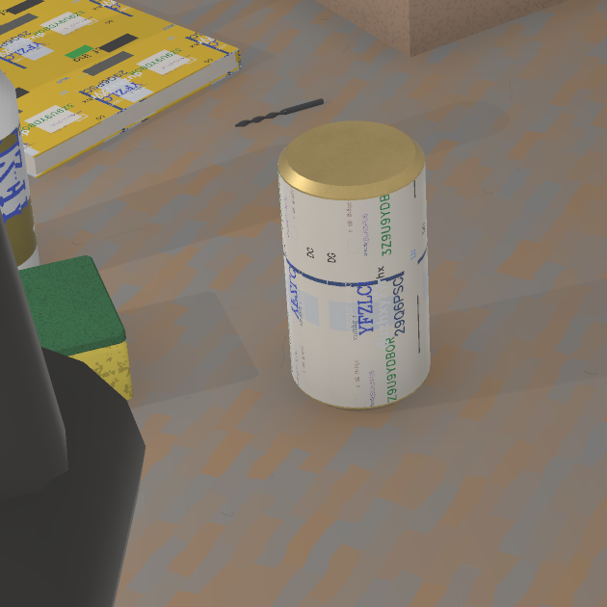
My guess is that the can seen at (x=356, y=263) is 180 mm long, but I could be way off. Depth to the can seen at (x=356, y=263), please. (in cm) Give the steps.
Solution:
True size ≈ 13.4 cm
Edge pixels: (348, 122), (367, 410)
Apparent size = √((367 - 348)² + (410 - 122)²) = 289 px
Focal length ≈ 1960 px
Distance = focal length · true size / apparent size = 1960 · 13.4 / 289 = 90.9 cm
